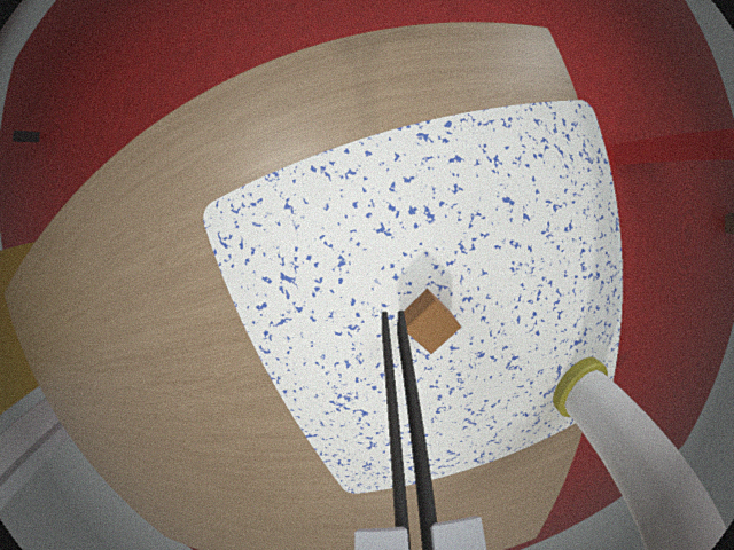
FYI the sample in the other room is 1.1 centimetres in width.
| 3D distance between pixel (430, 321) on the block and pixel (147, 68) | 184 centimetres |
